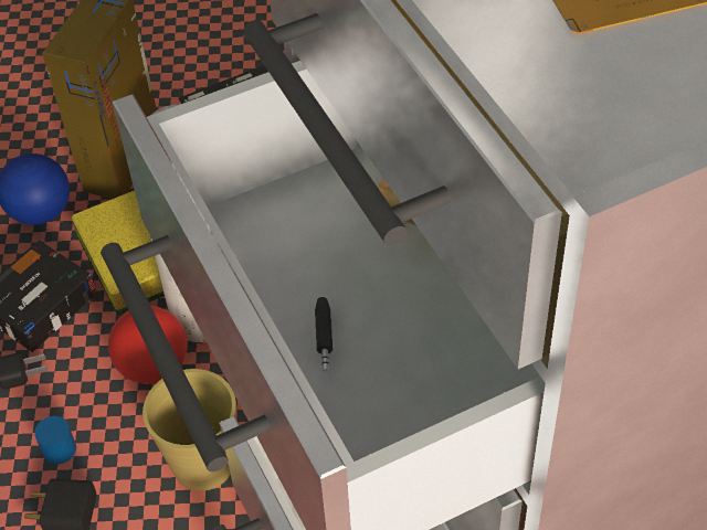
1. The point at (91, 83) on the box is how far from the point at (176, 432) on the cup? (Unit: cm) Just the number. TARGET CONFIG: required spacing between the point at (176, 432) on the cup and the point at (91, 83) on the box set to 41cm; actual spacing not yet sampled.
31.1
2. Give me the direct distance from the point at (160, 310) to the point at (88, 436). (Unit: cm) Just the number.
12
